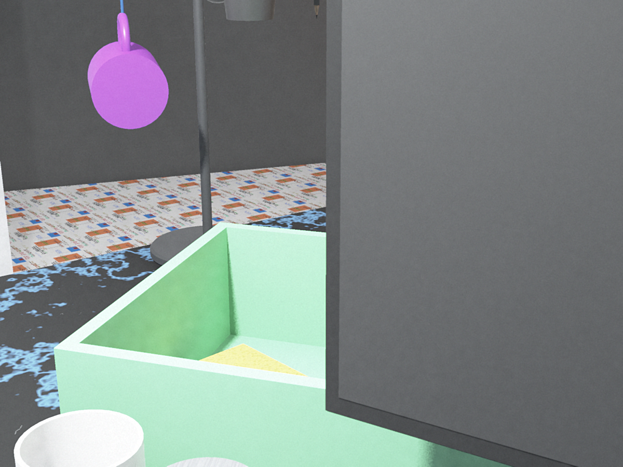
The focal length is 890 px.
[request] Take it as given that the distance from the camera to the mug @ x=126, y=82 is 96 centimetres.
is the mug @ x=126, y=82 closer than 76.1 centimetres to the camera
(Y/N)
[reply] N
